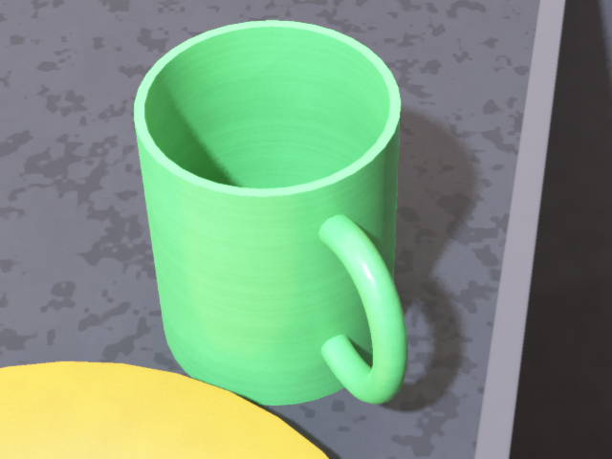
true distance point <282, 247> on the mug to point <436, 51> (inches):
8
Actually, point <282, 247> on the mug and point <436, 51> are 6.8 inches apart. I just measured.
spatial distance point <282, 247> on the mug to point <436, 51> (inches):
6.8
